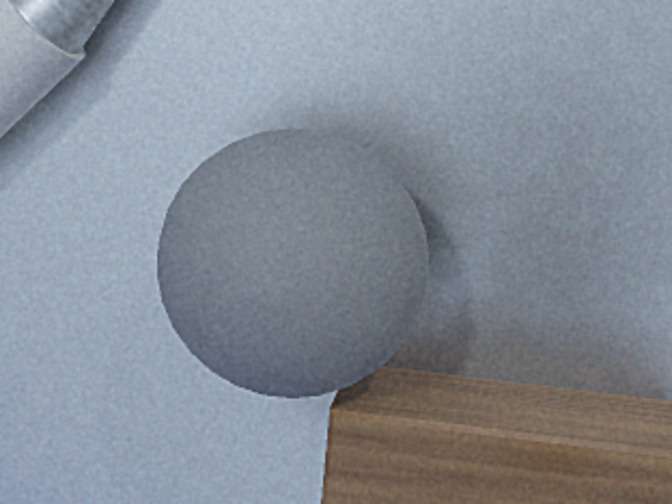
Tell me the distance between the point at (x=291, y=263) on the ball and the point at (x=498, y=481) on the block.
around 4.8 centimetres
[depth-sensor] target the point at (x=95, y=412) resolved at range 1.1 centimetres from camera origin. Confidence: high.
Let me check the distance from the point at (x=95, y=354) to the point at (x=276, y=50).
around 6.1 centimetres
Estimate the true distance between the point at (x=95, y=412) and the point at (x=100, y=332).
around 1.4 centimetres
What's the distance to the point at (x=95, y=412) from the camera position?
1.1 centimetres can't be right. It looks like about 21.6 centimetres.
